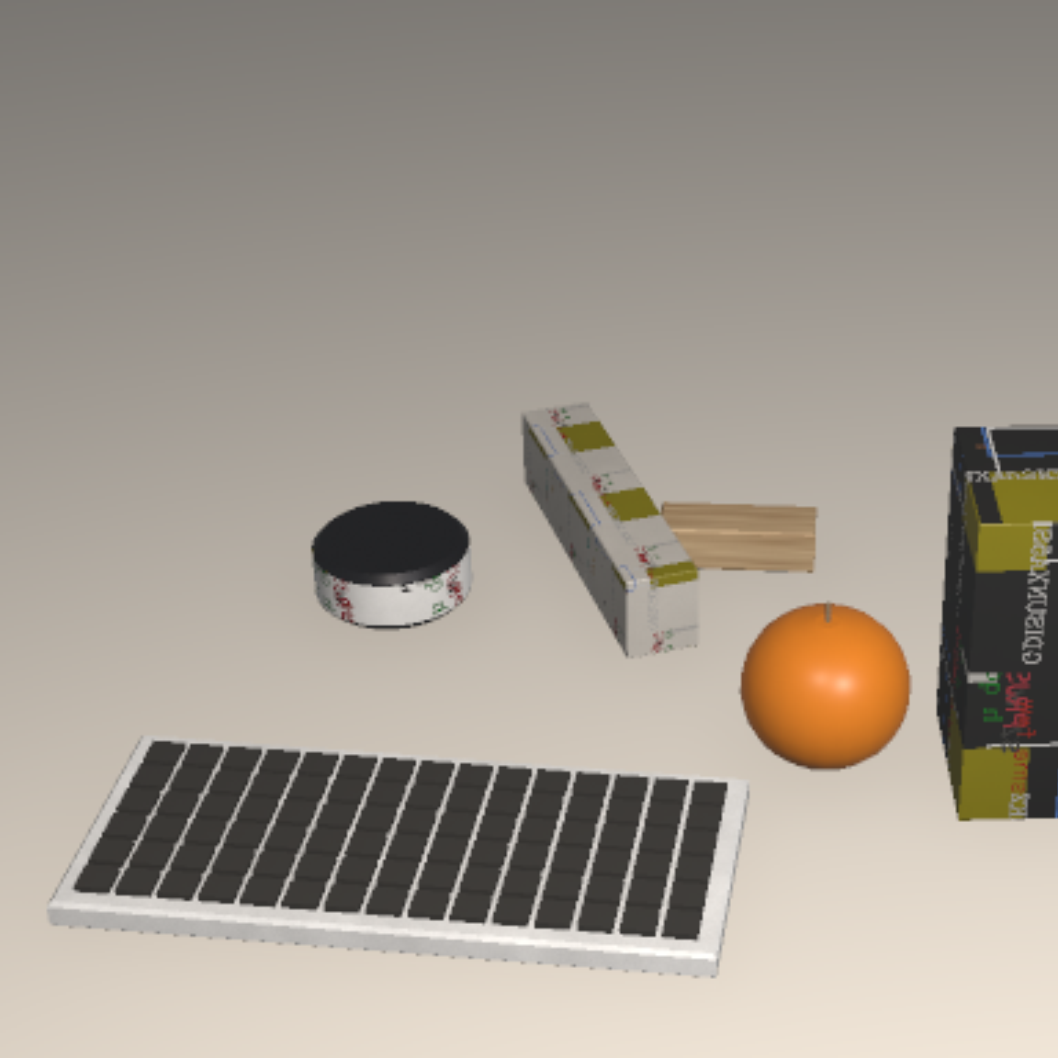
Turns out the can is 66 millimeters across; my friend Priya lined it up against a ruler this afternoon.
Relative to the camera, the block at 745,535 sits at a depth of 1075 millimeters.
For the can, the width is 66 millimeters.
